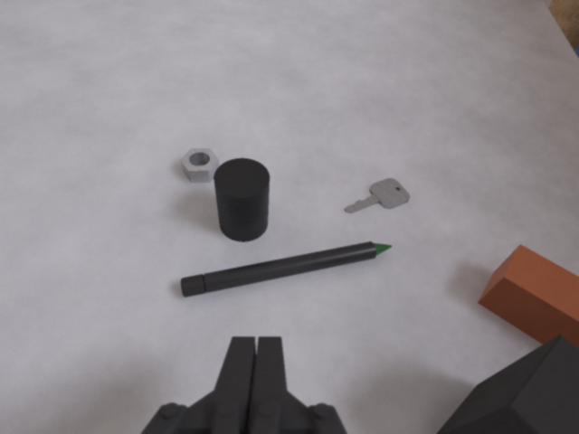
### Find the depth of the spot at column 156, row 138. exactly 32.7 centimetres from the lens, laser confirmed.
I'll go with the given 32.7 centimetres.

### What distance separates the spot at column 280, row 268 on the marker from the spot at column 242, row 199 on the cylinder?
5 centimetres

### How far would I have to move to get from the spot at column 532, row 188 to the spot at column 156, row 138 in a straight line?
I get 32.5 centimetres.

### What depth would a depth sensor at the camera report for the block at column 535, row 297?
The camera is 21.6 centimetres from the block at column 535, row 297.

